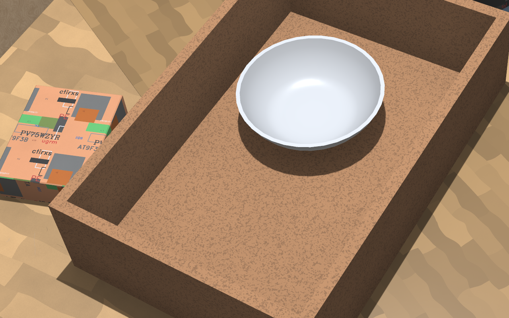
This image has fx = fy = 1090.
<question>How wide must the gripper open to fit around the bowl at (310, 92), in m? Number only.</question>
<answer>0.112</answer>
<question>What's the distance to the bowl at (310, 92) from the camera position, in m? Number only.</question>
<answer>0.862</answer>
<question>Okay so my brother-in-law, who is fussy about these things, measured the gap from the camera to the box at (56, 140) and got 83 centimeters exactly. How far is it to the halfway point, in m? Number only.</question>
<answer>0.415</answer>
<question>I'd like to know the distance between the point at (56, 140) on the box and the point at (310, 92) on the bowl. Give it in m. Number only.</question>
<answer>0.2</answer>
